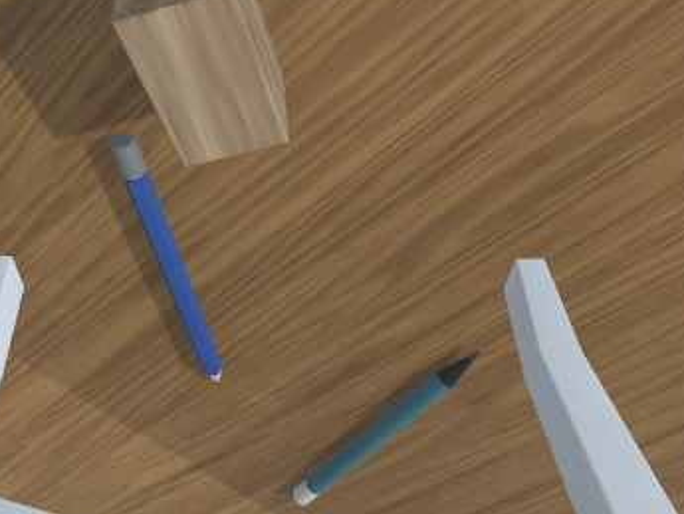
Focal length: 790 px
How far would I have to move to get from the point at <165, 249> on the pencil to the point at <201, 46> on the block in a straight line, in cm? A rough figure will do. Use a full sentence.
The segment joining the point at <165, 249> on the pencil and the point at <201, 46> on the block has a length of 10 centimeters.
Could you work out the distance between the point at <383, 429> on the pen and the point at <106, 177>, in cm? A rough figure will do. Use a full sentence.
From the point at <383, 429> on the pen to the point at <106, 177> it is 19 centimeters.
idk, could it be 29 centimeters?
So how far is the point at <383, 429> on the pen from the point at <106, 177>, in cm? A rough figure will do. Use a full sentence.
The segment joining the point at <383, 429> on the pen and the point at <106, 177> has a length of 19 centimeters.
